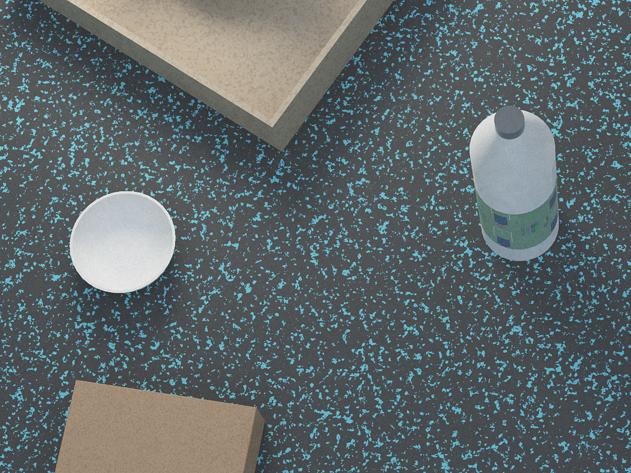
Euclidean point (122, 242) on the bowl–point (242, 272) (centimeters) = 15
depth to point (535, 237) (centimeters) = 221
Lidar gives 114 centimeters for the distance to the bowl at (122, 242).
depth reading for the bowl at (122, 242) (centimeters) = 114
